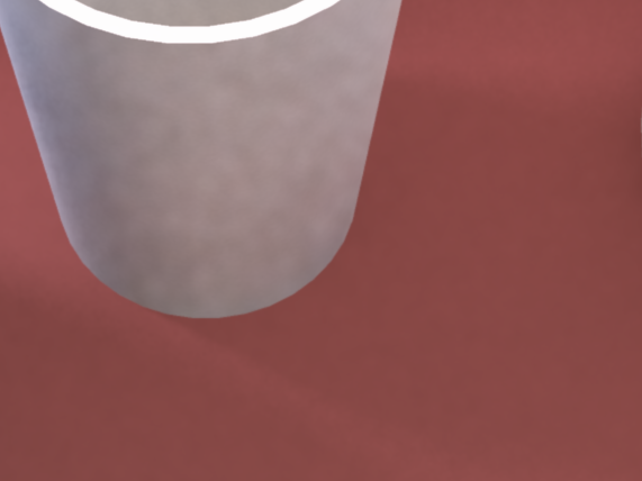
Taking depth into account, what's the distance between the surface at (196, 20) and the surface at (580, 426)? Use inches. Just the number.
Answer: 4
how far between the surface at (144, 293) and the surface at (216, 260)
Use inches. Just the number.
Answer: 0.9
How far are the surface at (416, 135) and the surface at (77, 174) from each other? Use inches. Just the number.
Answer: 3.2
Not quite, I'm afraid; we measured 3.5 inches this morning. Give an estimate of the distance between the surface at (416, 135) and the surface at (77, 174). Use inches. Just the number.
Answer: 3.5
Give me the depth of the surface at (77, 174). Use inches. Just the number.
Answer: 34.2
